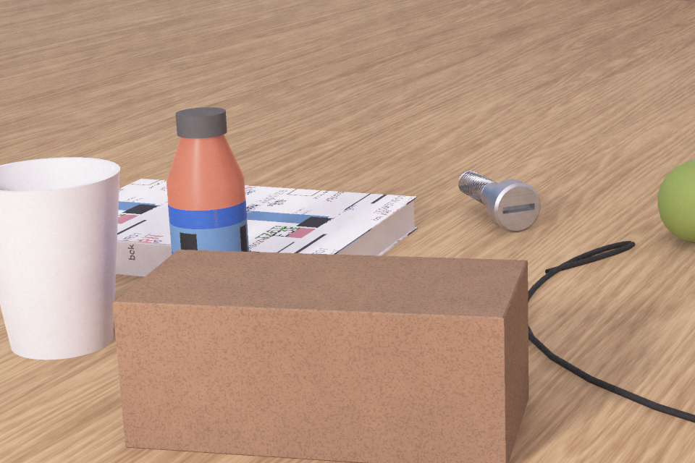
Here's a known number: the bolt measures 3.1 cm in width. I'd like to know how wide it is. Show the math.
Physical size ≈ 3.1 cm, as given
Answer: 3.1 cm
